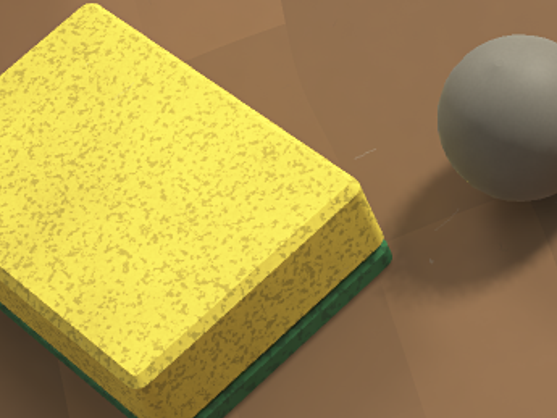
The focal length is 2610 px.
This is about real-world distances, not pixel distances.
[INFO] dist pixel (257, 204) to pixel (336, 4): 8.9 cm
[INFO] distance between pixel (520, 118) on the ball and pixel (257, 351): 7.5 cm
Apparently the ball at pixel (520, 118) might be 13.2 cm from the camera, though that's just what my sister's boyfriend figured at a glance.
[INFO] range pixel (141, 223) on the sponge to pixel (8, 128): 5 cm
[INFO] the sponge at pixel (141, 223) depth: 56.5 cm
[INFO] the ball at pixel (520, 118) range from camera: 54.5 cm
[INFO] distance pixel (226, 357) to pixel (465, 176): 6.4 cm
